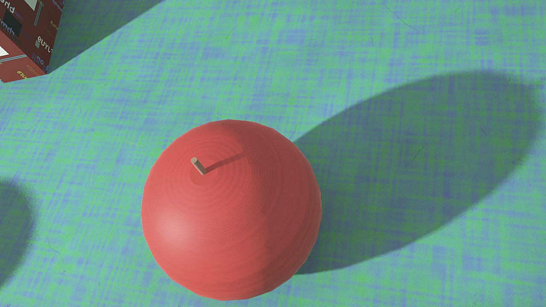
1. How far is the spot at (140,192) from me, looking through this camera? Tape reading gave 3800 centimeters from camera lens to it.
Roughly 27.9 centimeters. The 3800 centimeters figure must have the wrong number or unit.
